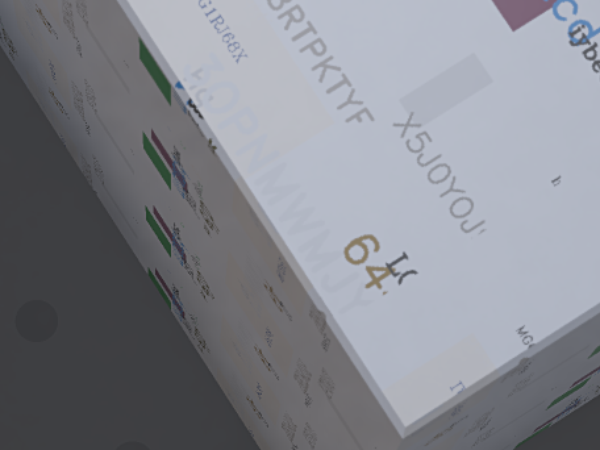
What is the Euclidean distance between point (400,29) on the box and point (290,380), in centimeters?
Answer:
7.4
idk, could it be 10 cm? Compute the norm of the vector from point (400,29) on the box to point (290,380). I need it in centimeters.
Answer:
7.4
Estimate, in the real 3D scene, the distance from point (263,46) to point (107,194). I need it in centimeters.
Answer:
14.8
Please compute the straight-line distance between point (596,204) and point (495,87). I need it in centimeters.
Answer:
1.6
